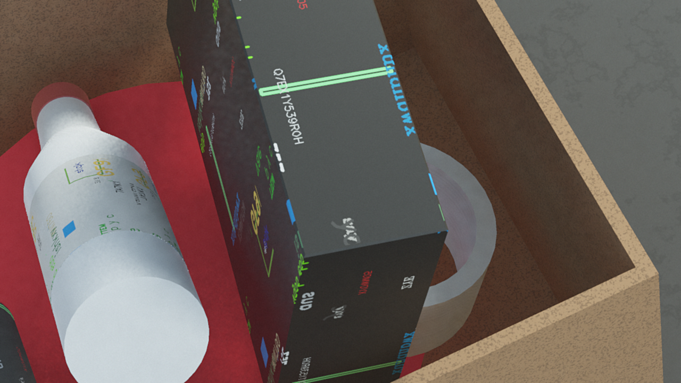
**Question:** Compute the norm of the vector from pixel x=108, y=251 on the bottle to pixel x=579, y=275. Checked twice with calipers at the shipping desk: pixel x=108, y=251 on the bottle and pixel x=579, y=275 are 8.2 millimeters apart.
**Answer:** I think there's been a mix-up: it looks like 254 millimeters, not 8.2 millimeters.

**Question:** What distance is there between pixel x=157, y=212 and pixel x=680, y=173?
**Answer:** 346 millimeters

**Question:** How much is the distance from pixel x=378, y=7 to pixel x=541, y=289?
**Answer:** 182 millimeters

